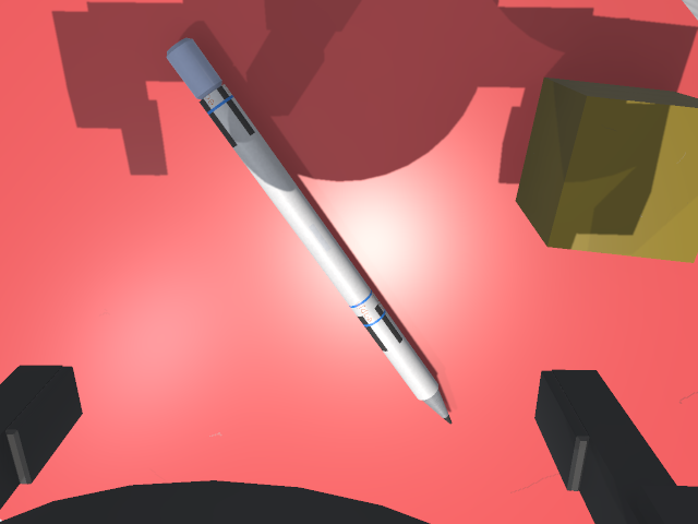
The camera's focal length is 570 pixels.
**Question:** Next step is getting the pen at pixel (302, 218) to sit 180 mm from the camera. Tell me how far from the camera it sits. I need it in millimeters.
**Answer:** 154

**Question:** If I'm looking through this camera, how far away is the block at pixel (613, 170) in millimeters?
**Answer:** 120

